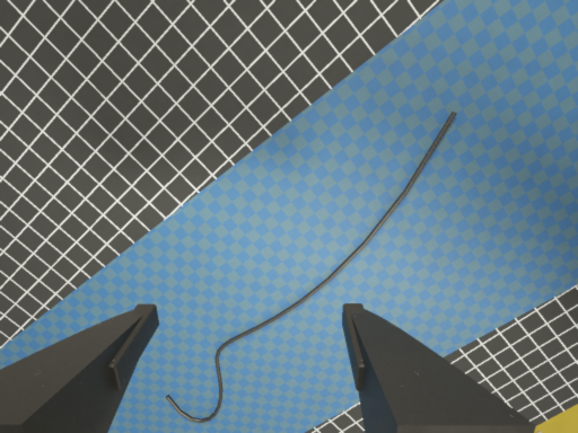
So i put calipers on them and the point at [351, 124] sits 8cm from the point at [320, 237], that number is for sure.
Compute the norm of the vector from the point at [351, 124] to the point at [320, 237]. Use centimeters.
8 cm
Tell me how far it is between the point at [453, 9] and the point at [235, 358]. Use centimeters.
28.5 cm
